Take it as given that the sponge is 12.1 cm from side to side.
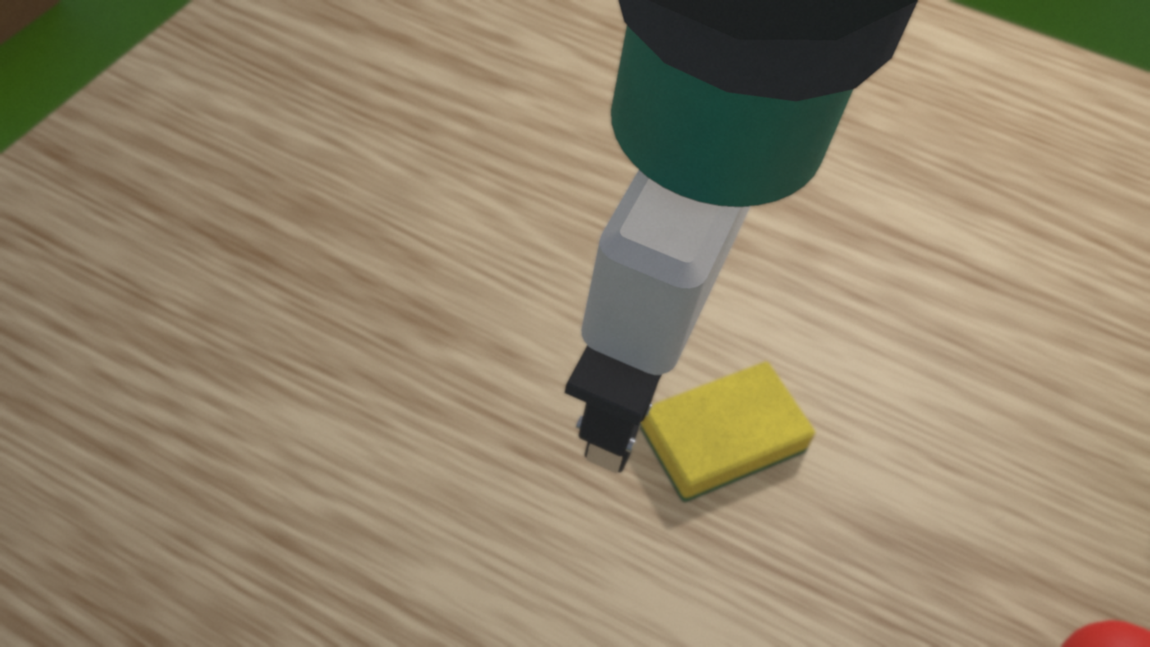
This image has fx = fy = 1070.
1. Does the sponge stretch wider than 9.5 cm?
Yes
